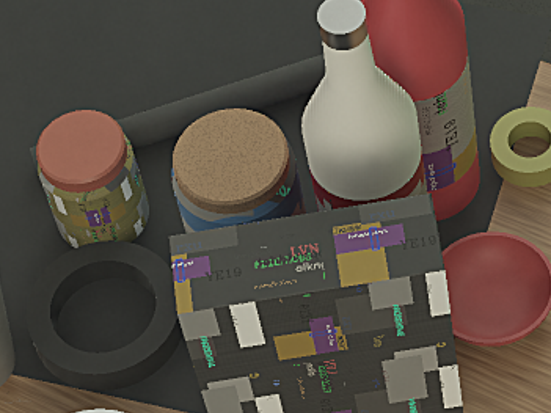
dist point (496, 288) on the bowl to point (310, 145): 0.22 m
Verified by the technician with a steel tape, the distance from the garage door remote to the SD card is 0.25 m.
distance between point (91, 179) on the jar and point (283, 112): 0.19 m
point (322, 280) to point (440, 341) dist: 0.11 m
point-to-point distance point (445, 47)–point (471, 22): 0.25 m
